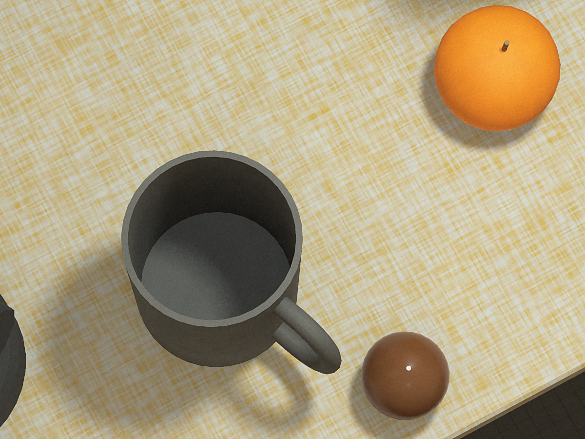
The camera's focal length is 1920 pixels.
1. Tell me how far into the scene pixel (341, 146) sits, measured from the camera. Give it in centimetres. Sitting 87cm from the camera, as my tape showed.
87
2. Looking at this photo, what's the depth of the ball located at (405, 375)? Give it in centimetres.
80.6
